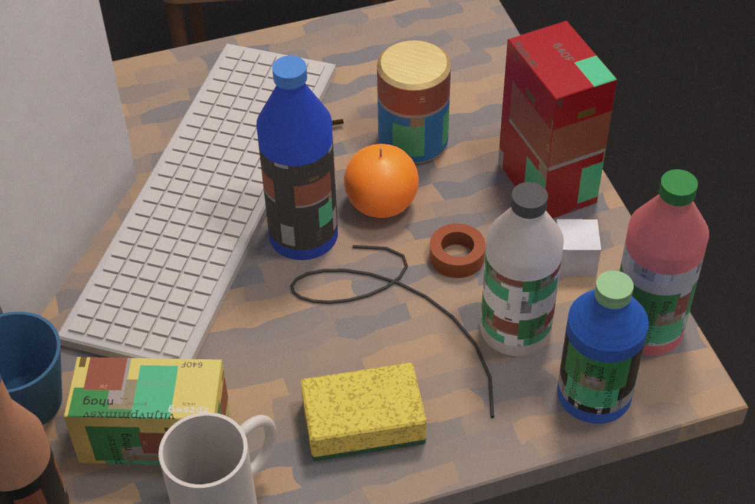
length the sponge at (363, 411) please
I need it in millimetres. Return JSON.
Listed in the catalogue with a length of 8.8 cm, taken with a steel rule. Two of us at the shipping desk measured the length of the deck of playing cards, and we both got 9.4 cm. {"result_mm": 88}
